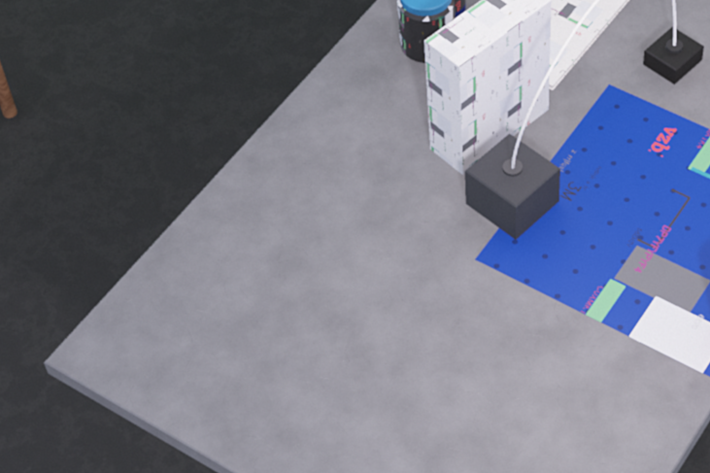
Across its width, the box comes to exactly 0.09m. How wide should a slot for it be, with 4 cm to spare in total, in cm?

13 cm

